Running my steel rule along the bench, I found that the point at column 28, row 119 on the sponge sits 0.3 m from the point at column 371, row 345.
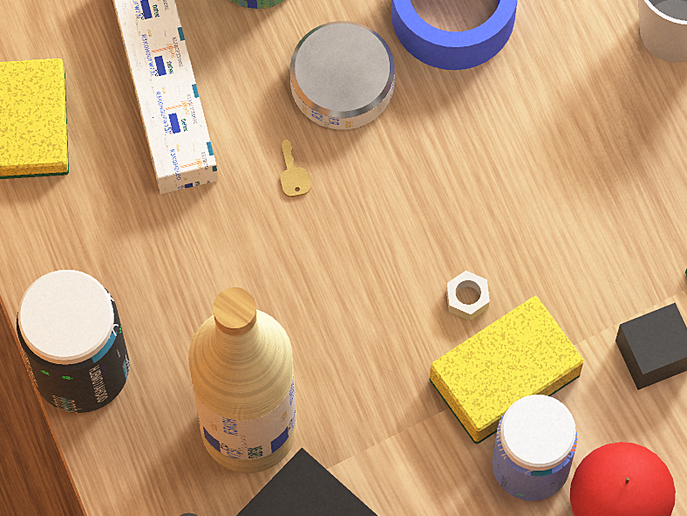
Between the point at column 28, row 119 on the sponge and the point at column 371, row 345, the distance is 0.3 m.
